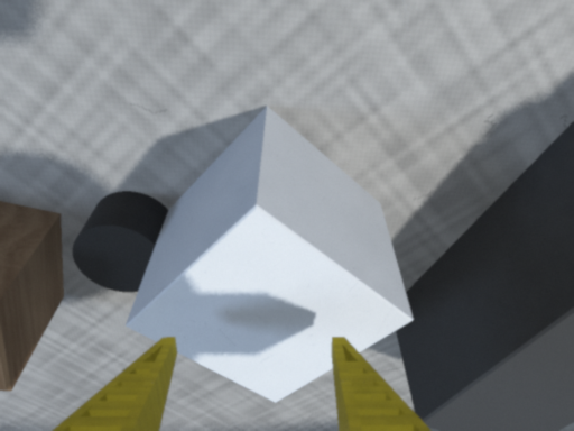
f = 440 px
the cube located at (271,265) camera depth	4.3 inches
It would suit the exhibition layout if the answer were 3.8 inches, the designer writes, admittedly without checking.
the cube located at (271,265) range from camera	4.3 inches
